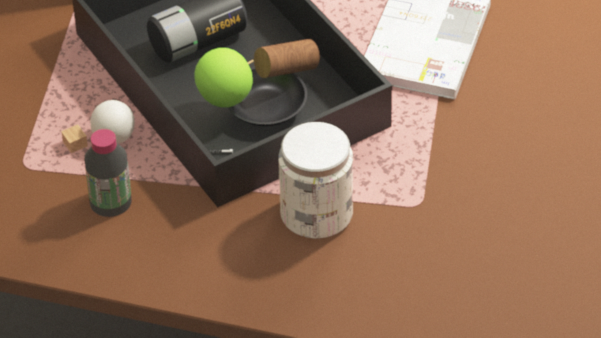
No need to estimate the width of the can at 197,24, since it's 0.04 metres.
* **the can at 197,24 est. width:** 0.04 metres.
